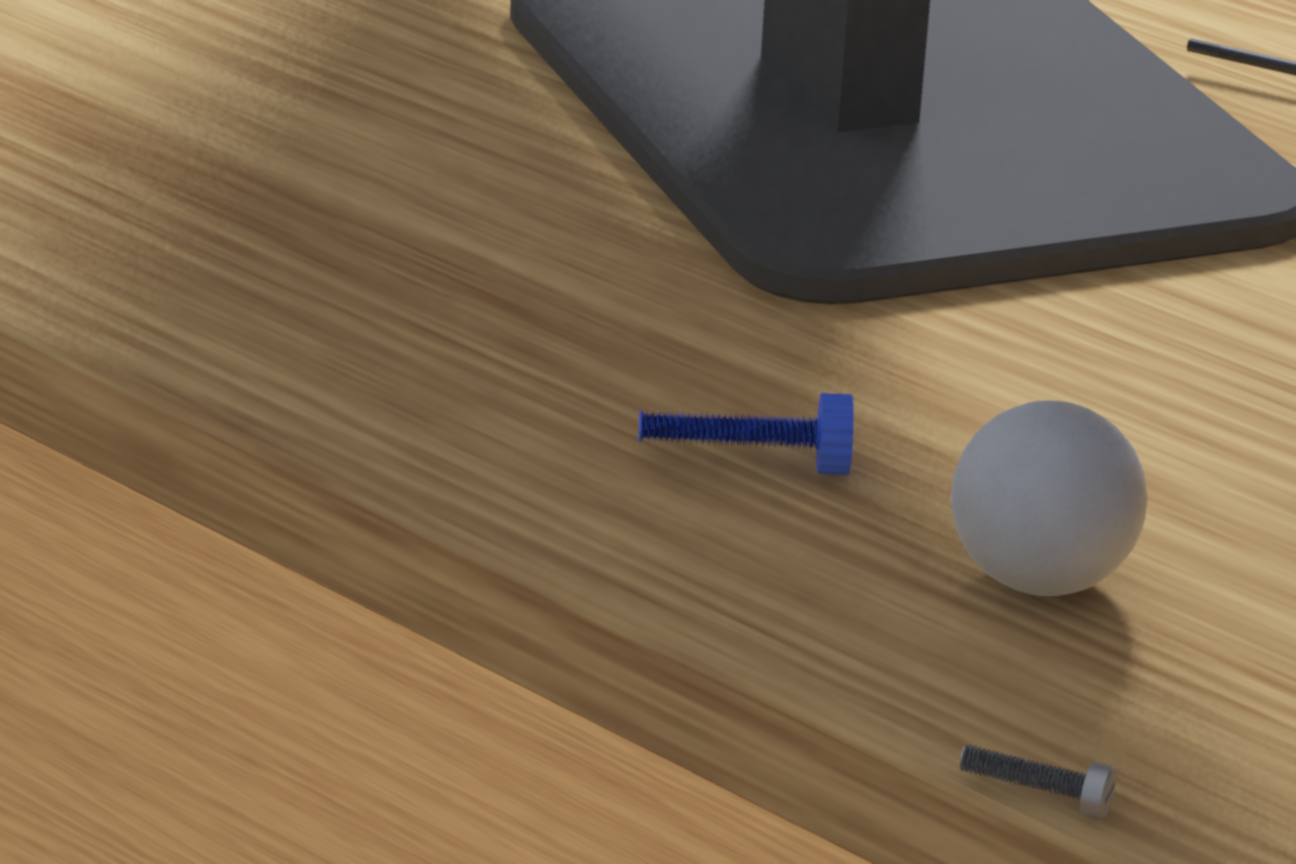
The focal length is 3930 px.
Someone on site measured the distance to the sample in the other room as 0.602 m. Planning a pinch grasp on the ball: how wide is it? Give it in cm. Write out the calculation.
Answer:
Depth ≈ 87.5 cm
Edges: (953, 514), (1144, 482)
Size in the image = √((1144 − 953)² + (514 − 482)²) = 194 px
Actual size = depth × size in the image / focal length = 87.5 × 194 / 3930 = 4.3 cm
